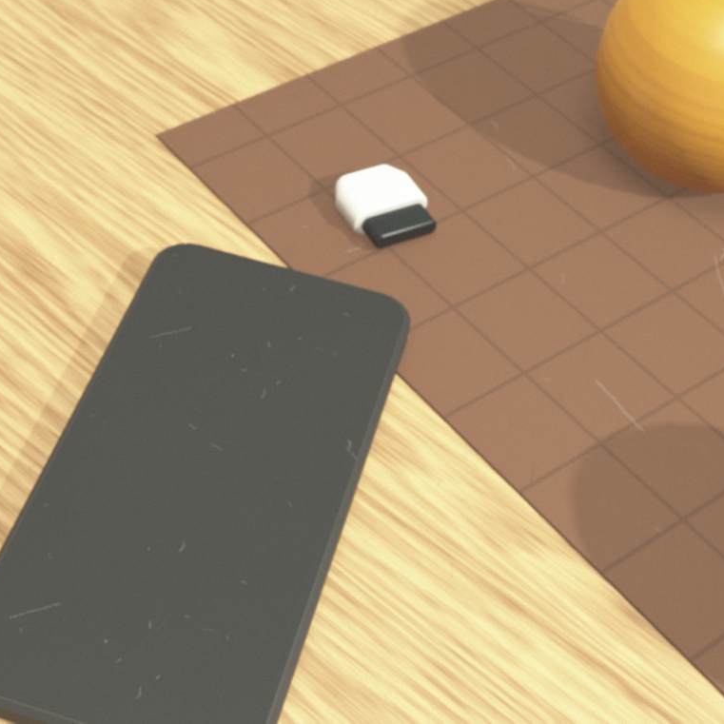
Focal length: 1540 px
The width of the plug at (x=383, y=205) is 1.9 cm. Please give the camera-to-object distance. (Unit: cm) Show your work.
True span = 1.9 cm (your figure)
Endpoints: (344, 217), (423, 194)
Apparent span = √((423 - 344)² + (217 - 194)²) = 82 px
Depth = focal length × true span / apparent span = 1540 × 1.9 / 82 = 35.7 cm
